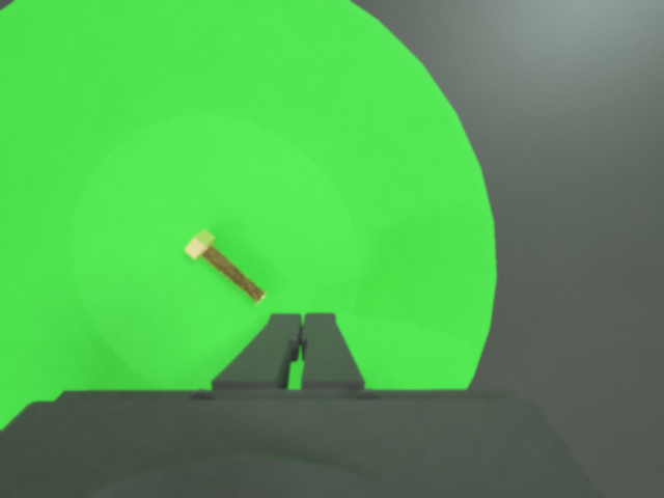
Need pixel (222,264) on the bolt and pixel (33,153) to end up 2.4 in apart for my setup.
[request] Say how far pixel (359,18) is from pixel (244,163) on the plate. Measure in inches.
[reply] ~2.2 in
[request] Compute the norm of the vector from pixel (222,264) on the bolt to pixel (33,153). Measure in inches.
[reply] 2.8 in
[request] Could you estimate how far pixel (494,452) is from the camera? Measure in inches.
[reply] The camera is 2.5 in from pixel (494,452).
